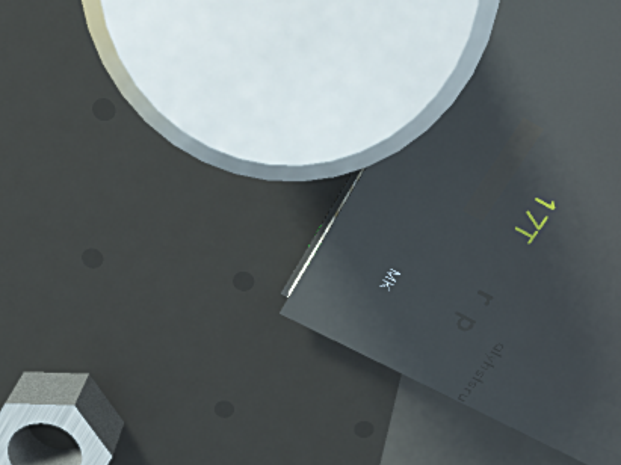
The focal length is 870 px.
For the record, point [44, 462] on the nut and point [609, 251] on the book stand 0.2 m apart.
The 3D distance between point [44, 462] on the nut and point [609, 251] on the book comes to 0.2 m.
